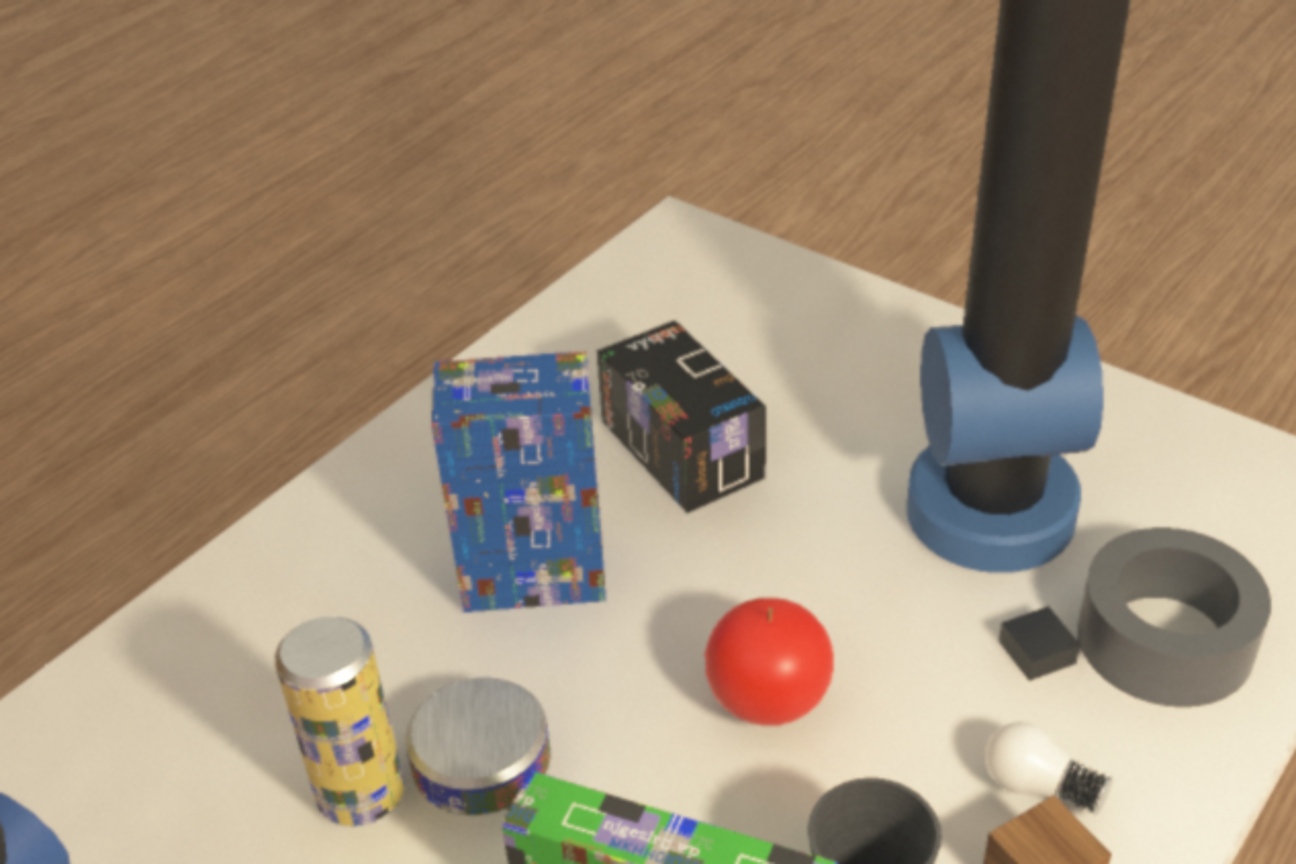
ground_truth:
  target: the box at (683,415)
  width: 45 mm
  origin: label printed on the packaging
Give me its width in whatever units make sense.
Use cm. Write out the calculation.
True size = 4.5 cm (given)
Answer: 4.5 cm
